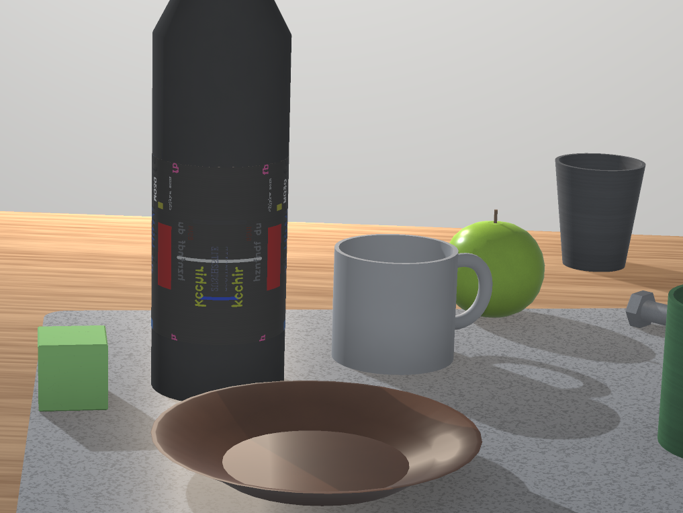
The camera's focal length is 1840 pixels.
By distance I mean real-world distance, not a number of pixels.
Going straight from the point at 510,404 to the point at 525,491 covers 153 millimetres.
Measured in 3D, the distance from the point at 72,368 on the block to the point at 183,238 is 106 millimetres.
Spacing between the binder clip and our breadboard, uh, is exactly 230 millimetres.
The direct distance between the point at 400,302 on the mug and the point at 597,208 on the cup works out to 338 millimetres.
